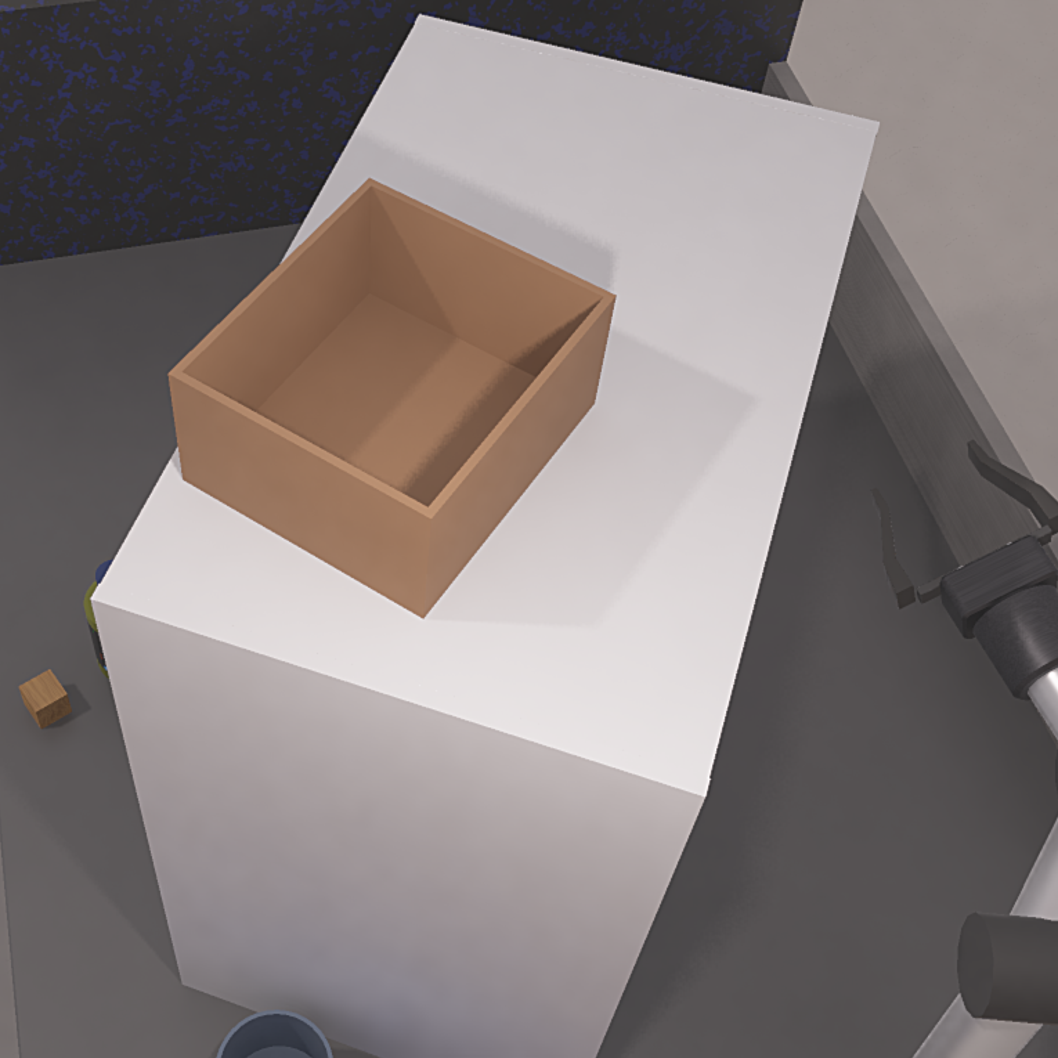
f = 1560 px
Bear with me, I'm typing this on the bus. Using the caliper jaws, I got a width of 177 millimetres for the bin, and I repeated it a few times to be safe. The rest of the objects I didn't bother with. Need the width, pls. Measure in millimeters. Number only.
177
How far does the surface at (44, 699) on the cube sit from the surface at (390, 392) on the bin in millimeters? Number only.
605
